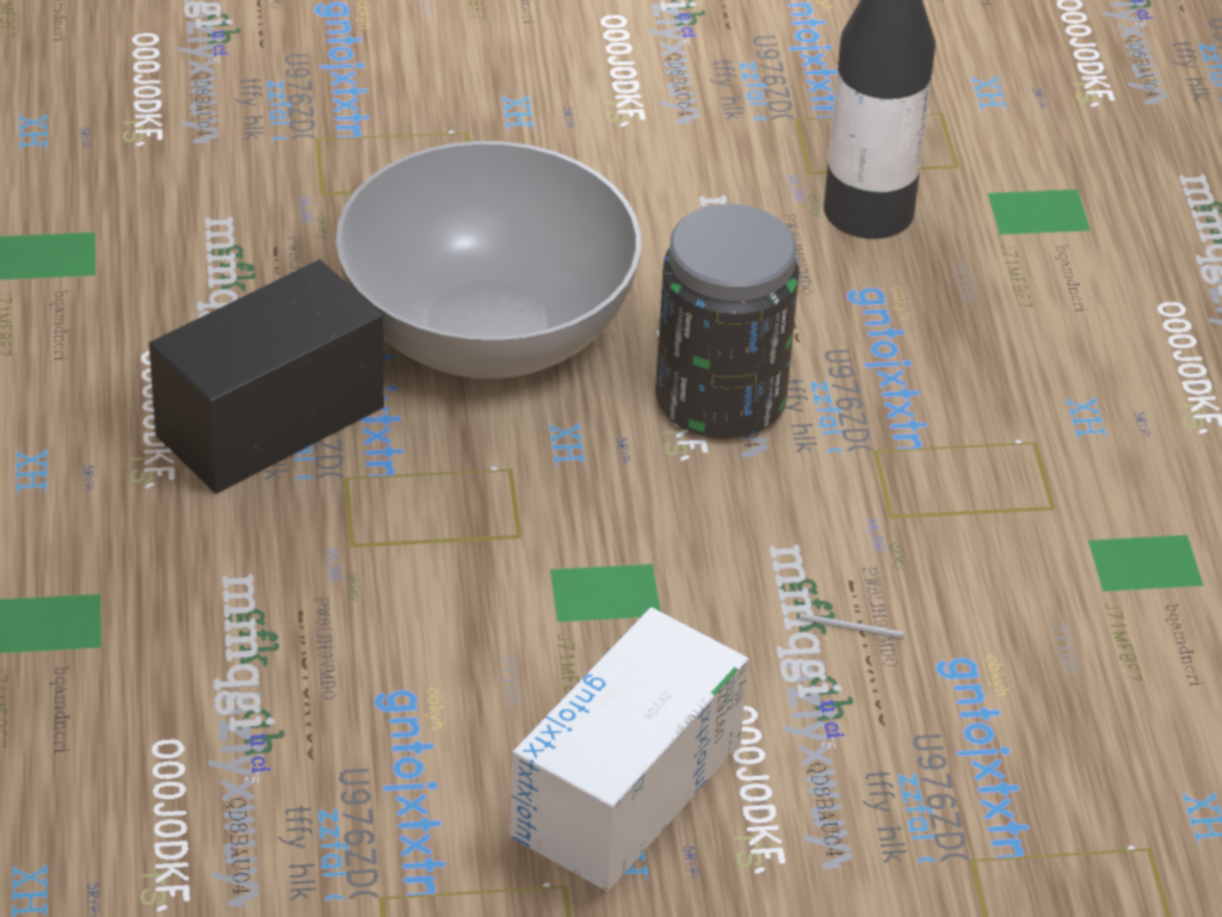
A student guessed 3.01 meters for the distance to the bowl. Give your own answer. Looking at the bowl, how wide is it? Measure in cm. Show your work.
Depth: about 221.7 cm
Endpoints: (339, 259), (637, 259)
Size in the image = 637 - 339 = 298 px
Focal length: about 3590 px
True size = depth * size in the image / focal length = 221.7 * 298 / 3590 = 18.4 cm
